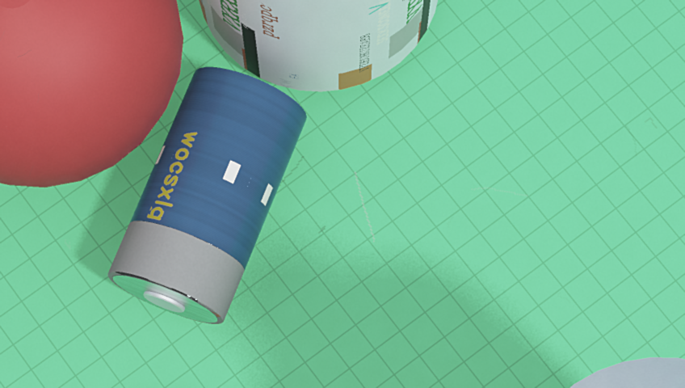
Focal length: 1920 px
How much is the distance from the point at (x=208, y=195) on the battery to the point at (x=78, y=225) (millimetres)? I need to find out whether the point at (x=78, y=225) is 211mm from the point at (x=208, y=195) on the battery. 50mm
